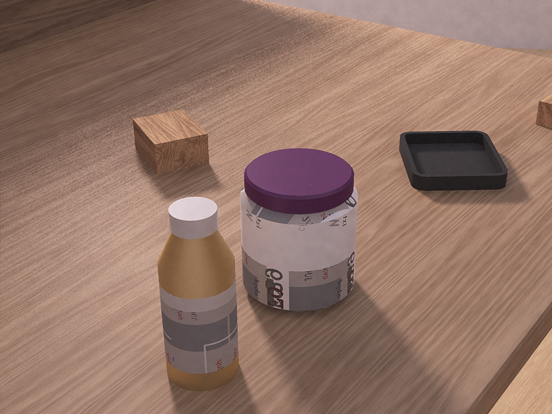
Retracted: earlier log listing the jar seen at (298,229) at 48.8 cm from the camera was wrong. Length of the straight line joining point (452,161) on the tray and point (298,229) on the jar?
The distance is about 30.6 cm.
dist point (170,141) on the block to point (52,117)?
Around 20.3 cm, point to point.
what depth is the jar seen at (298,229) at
Estimated at 60.5 cm.
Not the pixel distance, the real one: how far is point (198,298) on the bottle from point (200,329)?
The distance is about 2.3 cm.
